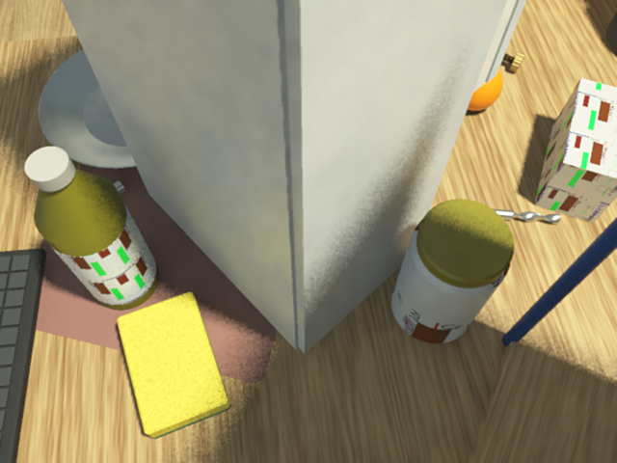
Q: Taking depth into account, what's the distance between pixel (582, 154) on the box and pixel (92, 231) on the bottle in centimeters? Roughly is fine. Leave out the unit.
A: 45
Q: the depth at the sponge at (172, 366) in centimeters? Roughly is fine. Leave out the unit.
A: 50
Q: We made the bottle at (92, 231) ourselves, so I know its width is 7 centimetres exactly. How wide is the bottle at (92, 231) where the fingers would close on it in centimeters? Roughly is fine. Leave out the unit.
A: 7
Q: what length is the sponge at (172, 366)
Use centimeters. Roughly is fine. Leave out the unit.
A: 12
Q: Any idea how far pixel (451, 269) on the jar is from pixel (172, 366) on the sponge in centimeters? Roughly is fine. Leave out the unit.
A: 28
